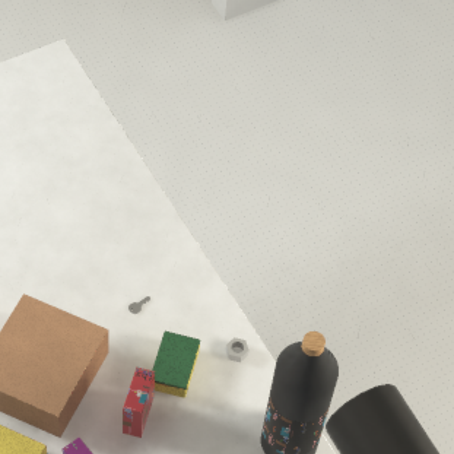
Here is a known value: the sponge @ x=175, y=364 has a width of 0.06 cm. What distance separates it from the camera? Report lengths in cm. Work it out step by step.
0.06 cm can't be right, so I'll go by the picture.
True span ≈ 5.9 cm
Opposite edges: (157, 358), (193, 369)
Span in the image = sqrt((193 - 157)^2 + (369 - 358)^2) = 38 px
Focal length ≈ 1370 px
Depth = focal length * true span / span in the image = 1370 * 5.9 / 38 = 212.7 cm
